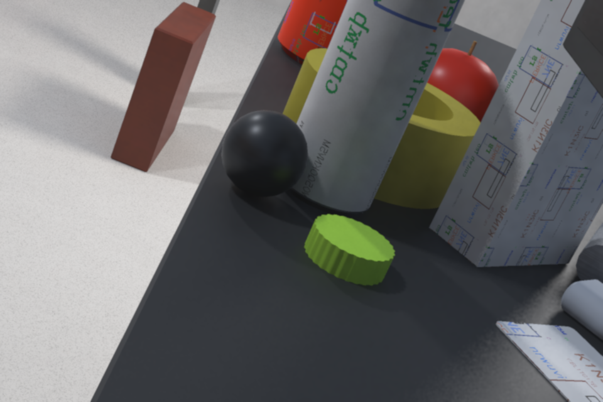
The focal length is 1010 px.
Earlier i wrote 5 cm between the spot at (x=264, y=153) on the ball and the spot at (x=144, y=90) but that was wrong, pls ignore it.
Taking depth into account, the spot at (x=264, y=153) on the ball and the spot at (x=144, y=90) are 169.6 cm apart.
